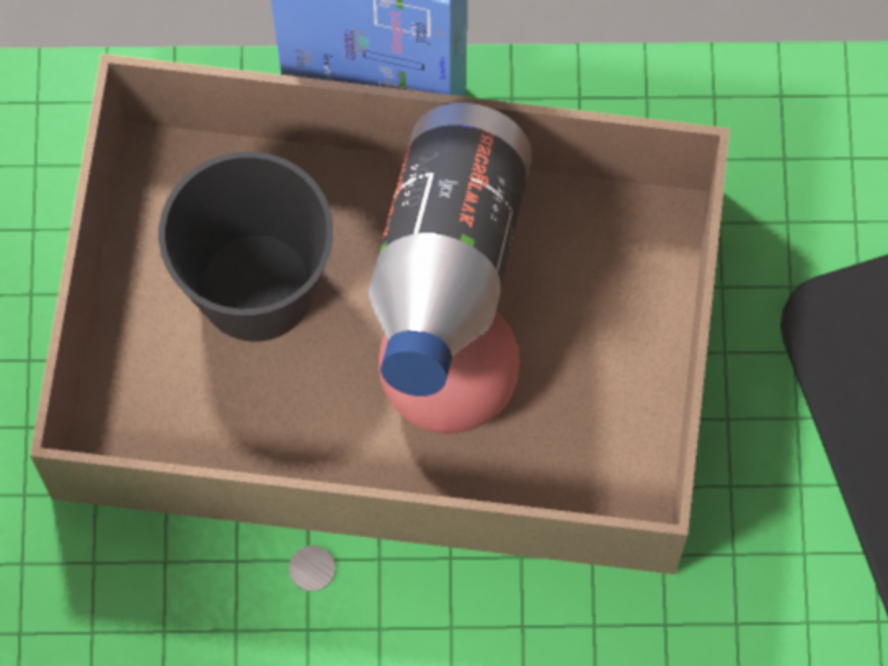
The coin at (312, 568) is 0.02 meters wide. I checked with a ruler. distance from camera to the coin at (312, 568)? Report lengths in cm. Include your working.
Real span = 2.0 cm (your figure)
Edges: (289, 568), (335, 568)
Apparent span = 335 - 289 = 46 px
Focal length ≈ 2880 px
Depth = focal length · real span / apparent span = 2880 · 2.0 / 46 = 125.2 cm
